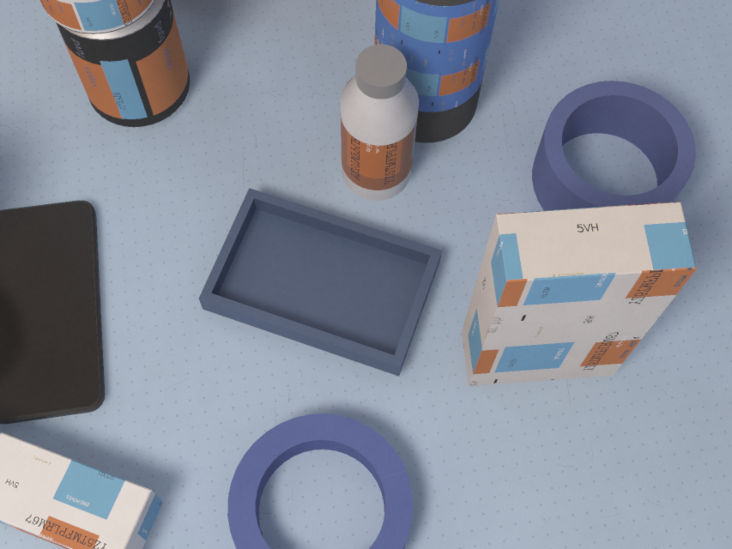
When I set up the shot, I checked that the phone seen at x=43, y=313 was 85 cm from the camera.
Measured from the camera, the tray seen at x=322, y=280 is 87.3 cm away.
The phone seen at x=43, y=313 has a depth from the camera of 85 cm.
